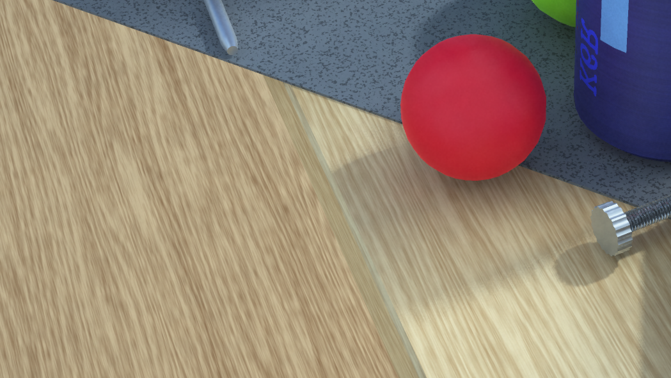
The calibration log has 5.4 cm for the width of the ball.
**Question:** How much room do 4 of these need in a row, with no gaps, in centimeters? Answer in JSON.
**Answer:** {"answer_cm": 21.6}

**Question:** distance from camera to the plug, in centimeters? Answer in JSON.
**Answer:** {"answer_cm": 82.7}

